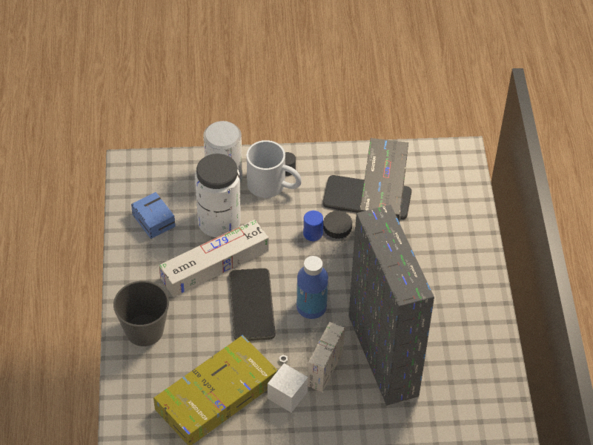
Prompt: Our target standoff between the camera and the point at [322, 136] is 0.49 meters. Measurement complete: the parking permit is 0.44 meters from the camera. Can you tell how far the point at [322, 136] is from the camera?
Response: 3.48 meters.

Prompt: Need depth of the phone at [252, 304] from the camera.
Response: 2.43 meters.

